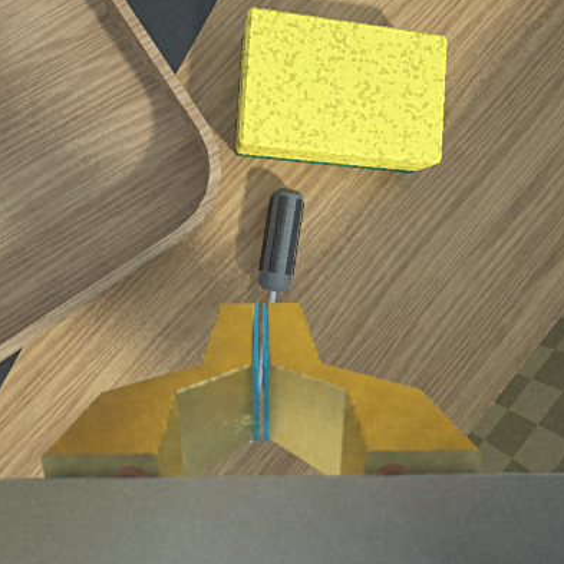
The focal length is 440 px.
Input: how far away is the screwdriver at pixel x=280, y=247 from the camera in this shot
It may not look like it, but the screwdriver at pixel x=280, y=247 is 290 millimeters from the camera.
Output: 290 millimeters
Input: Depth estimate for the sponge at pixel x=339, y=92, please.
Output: 274 millimeters
